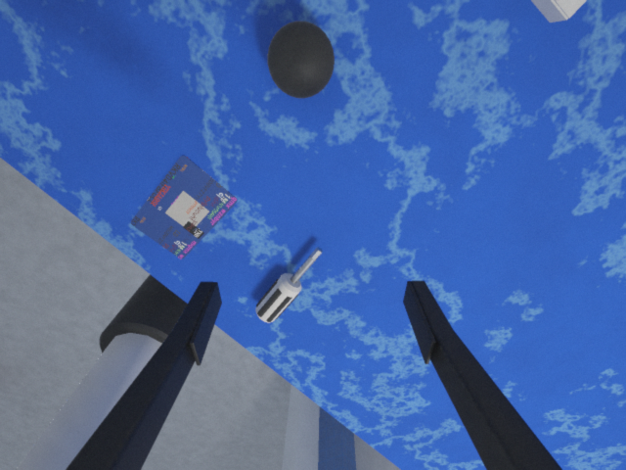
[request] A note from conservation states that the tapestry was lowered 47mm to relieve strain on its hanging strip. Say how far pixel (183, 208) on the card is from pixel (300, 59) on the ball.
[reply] 155mm
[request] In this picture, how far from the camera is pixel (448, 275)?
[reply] 279mm
